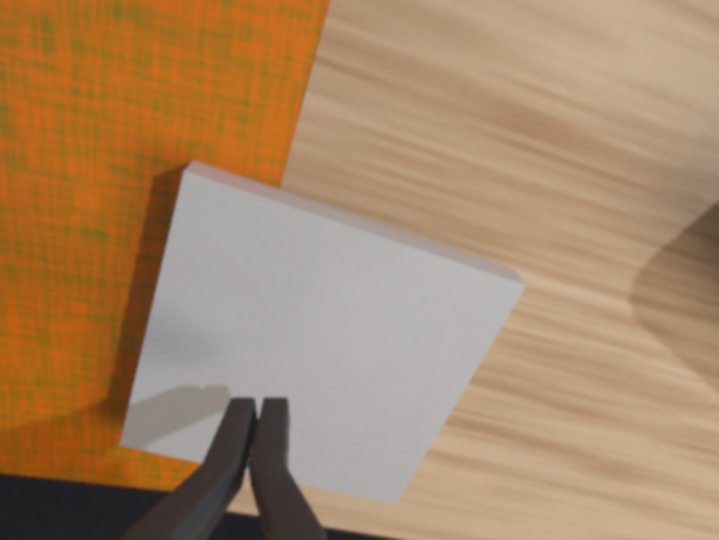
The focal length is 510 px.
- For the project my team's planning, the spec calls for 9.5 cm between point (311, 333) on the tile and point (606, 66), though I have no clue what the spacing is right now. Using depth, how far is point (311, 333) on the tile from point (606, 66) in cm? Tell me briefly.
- It's about 11.4 cm.
